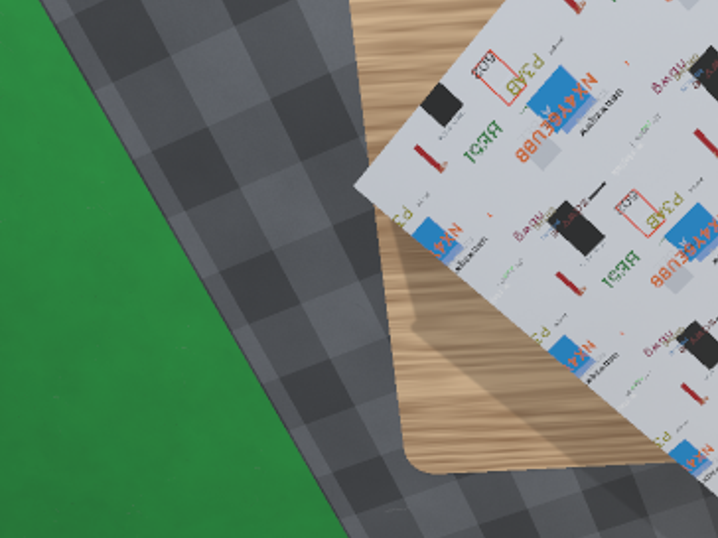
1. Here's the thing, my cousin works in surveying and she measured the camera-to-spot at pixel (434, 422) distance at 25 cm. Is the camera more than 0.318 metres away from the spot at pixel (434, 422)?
no
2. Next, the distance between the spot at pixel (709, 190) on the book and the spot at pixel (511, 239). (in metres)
about 0.052 metres
